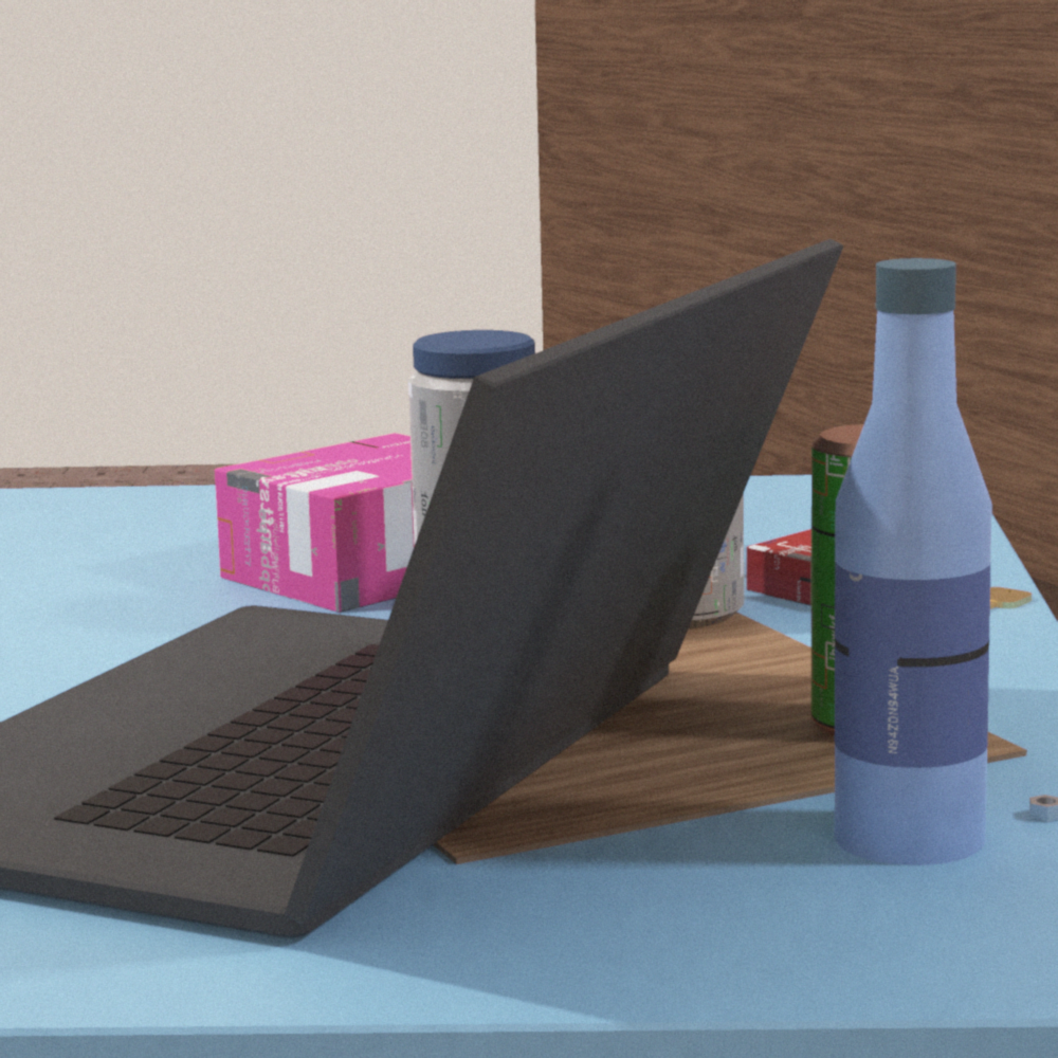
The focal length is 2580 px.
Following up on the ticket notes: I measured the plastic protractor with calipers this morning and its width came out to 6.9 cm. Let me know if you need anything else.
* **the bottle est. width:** 6 cm
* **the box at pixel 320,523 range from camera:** 138 cm
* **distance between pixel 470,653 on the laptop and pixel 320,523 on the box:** 43 cm
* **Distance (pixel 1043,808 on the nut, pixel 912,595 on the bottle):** 13 cm
